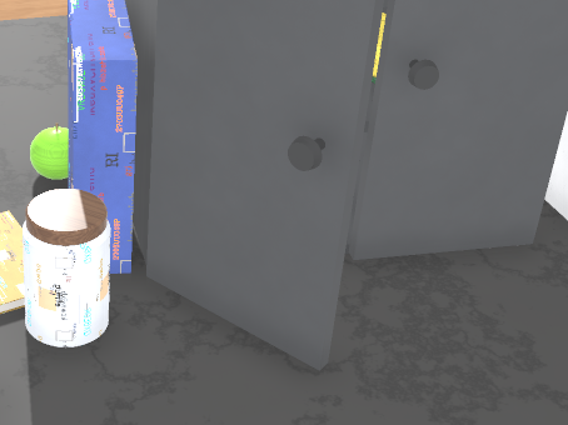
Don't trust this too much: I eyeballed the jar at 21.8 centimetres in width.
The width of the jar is 7.3 centimetres.
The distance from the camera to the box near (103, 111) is 94.6 centimetres.
